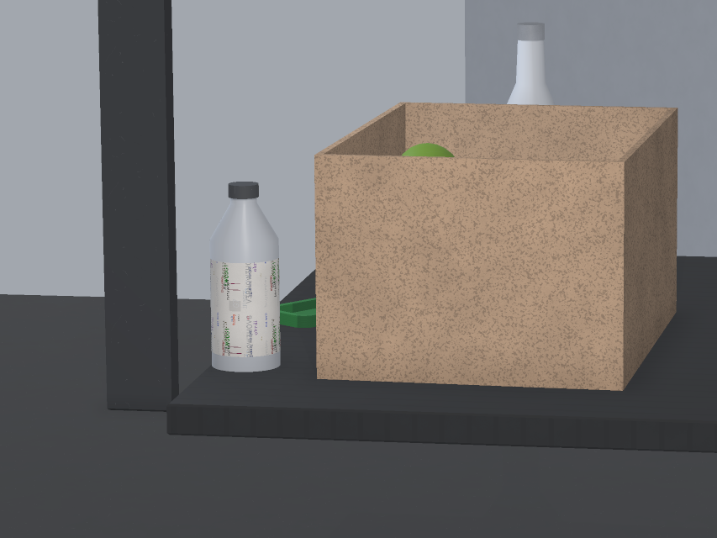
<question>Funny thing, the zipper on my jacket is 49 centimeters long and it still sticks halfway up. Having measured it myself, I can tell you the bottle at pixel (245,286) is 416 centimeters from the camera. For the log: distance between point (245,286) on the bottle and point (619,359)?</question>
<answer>48 centimeters</answer>
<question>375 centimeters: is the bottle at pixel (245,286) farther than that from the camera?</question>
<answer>Yes</answer>
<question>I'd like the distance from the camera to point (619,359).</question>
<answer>405 centimeters</answer>
